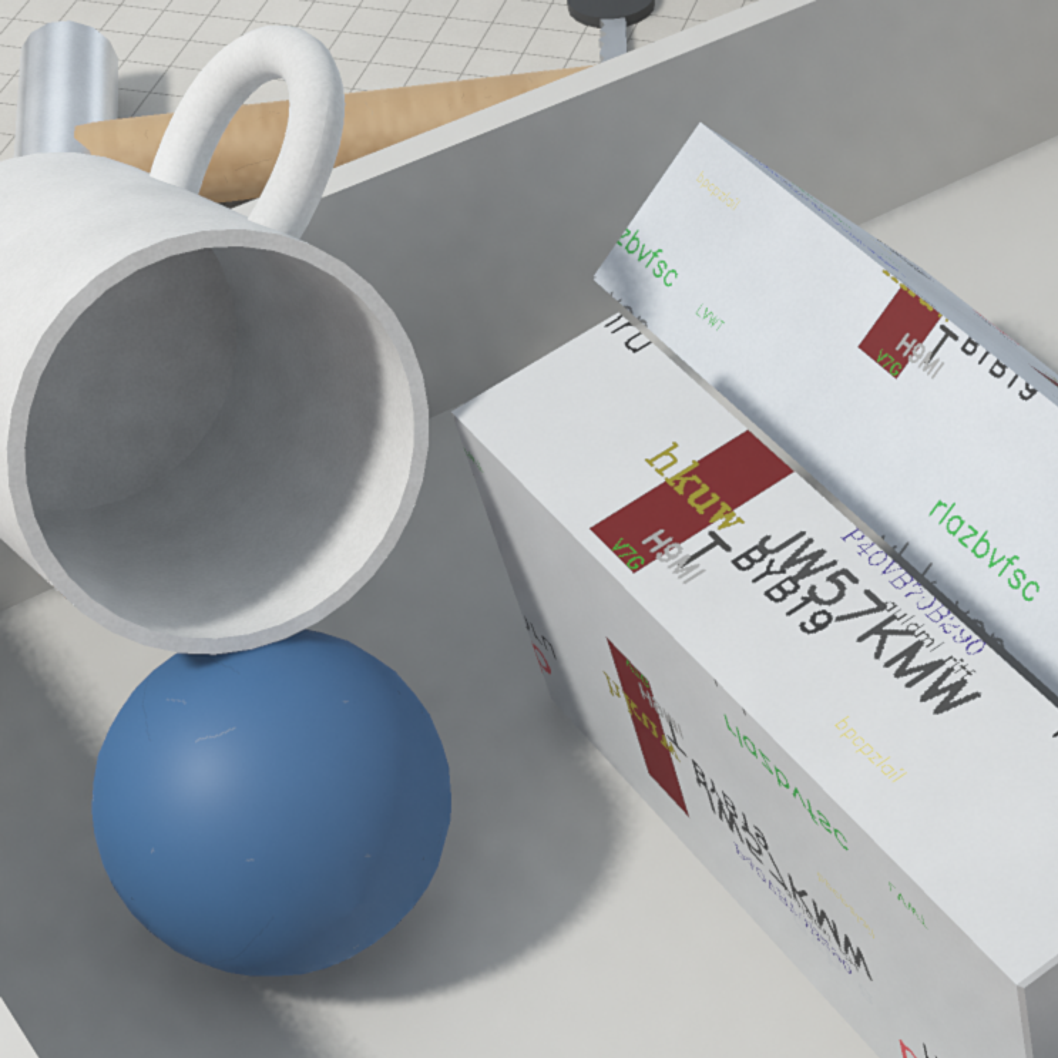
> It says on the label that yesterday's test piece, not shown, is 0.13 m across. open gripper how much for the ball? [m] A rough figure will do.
0.07 m
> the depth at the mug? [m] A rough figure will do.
It's 0.53 m away.
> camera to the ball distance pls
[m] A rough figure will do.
Close to 0.44 m.
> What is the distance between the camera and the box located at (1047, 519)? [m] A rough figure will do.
I'd say 0.46 m.
